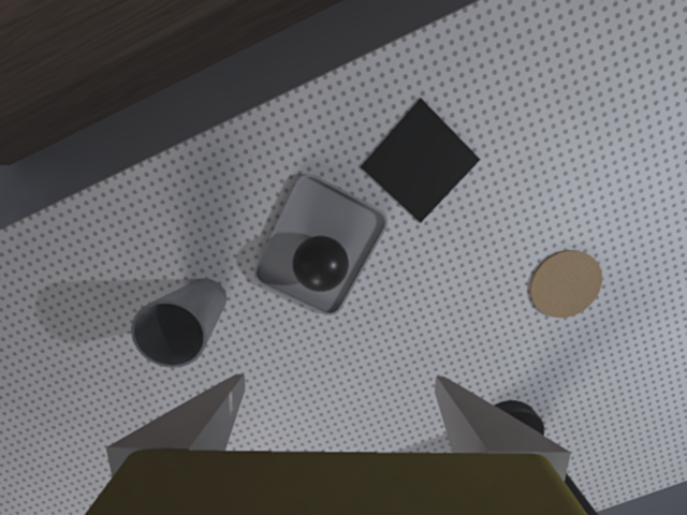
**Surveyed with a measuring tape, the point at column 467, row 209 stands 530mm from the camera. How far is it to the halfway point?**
265mm

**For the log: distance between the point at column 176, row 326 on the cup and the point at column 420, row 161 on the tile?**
443mm

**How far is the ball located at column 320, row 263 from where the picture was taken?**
456mm

